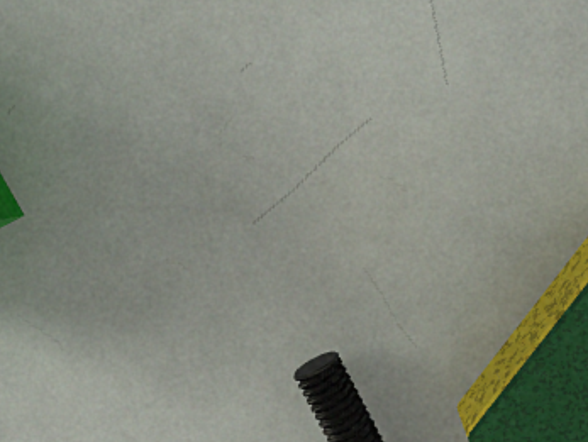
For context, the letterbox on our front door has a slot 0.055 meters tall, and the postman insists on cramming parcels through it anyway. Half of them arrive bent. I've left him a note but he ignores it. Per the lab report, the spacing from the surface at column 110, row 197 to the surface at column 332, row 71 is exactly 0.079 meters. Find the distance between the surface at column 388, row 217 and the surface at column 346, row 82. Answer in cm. approximately 4.3 cm
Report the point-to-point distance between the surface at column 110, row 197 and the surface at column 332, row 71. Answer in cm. 7.9 cm
